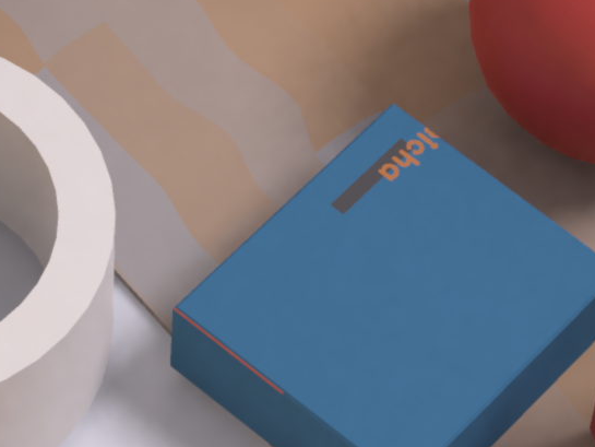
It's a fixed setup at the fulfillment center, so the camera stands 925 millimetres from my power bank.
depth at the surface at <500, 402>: 886 millimetres
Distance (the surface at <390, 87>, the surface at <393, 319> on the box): 91 millimetres
